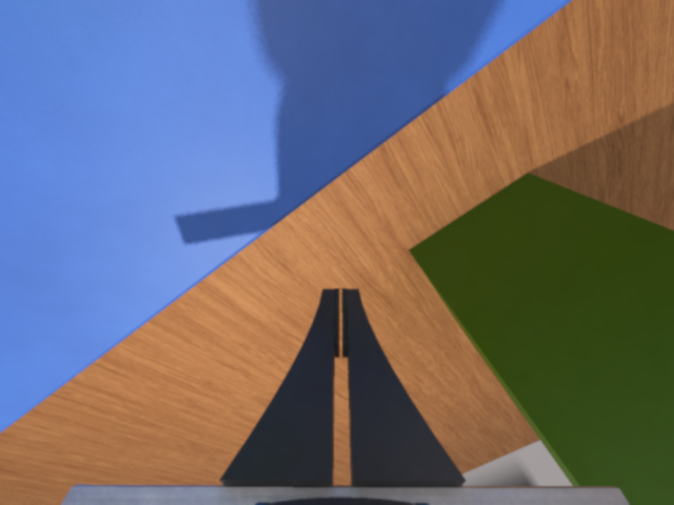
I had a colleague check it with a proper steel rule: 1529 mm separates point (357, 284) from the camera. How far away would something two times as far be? It works out to 3058 mm.
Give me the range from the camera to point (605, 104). That's 1203 mm.
